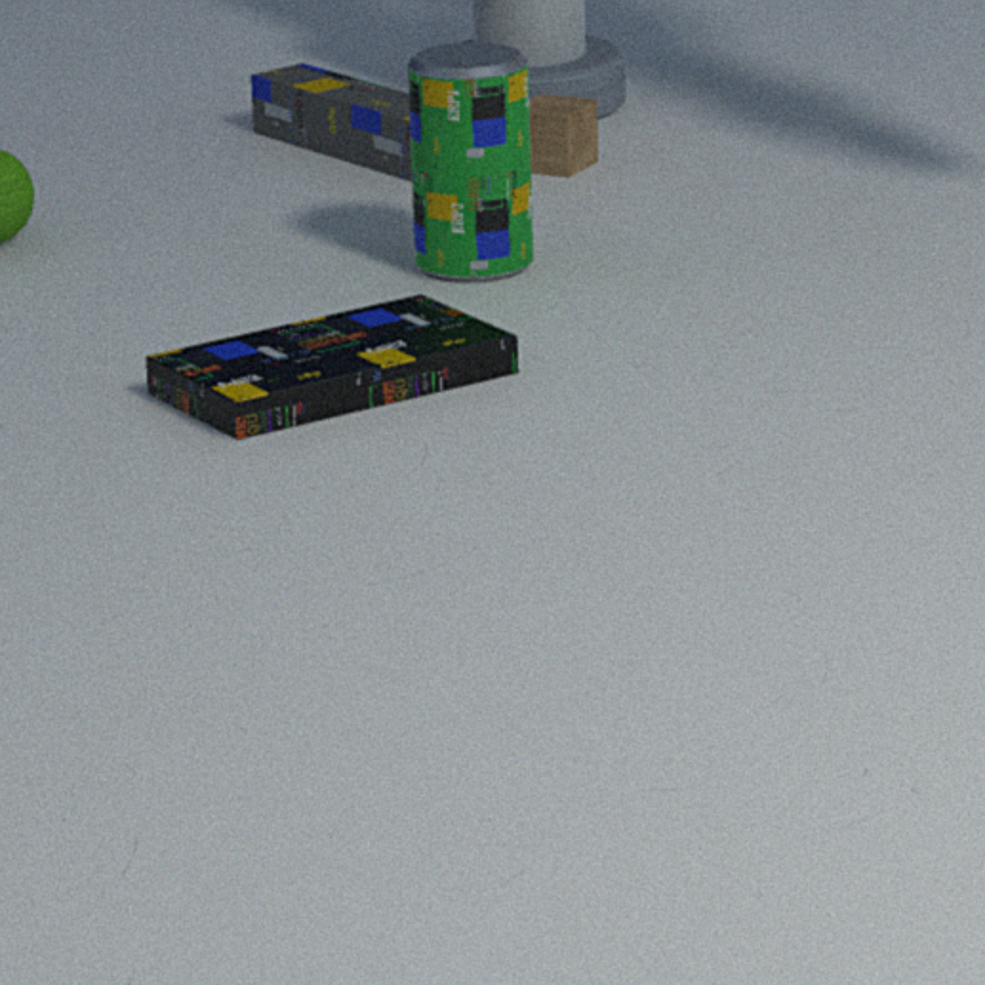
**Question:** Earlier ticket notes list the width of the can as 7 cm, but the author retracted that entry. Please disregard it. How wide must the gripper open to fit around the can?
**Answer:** Close to 6 cm.

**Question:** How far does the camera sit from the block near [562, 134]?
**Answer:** Maybe 255 cm.

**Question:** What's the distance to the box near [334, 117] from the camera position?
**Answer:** The depth is 261 cm.

